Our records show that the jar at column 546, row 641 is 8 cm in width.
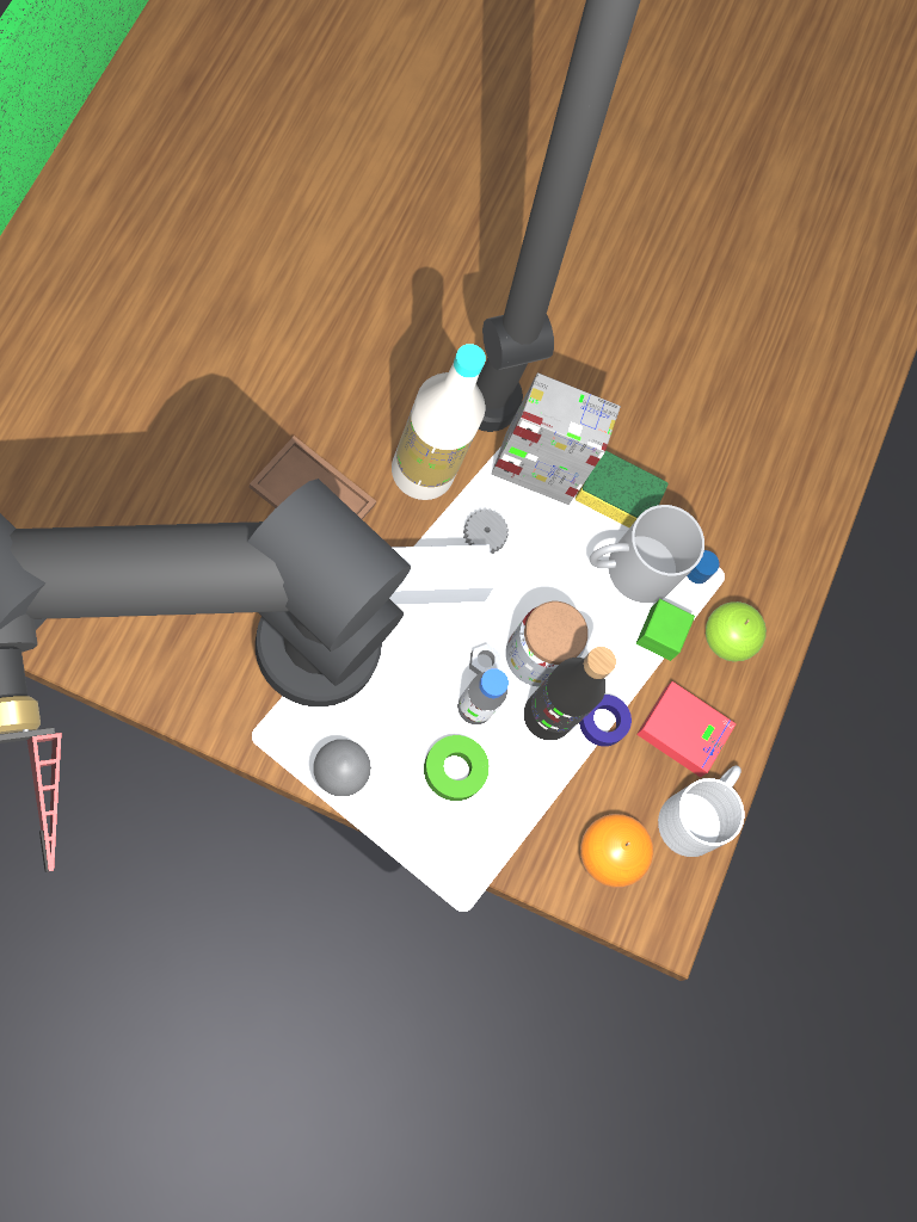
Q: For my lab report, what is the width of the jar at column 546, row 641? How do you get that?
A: True size ≈ 8.0 cm, as given
There's nothing to calculate: the width is 8.0 cm.
